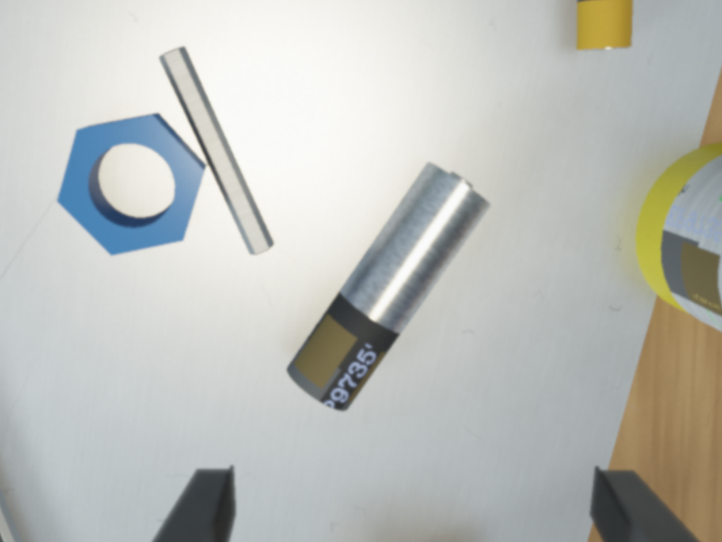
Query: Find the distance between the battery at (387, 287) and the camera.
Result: 8.3 inches.
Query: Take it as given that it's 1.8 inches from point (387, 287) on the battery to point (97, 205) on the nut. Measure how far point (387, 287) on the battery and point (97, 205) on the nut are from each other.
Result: 1.8 inches.
